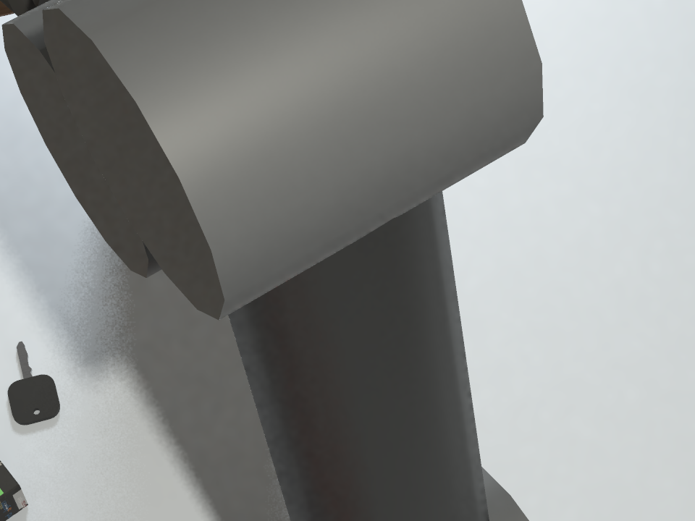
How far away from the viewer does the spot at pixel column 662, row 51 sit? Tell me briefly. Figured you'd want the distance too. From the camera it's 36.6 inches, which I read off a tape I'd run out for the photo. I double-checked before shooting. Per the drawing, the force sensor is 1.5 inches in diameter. Along the camera's viewing axis, the spot at pixel column 662, row 51 is 36.6 inches out.
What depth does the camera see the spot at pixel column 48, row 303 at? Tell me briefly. The distance from the camera to the spot at pixel column 48, row 303 is 33.7 inches.
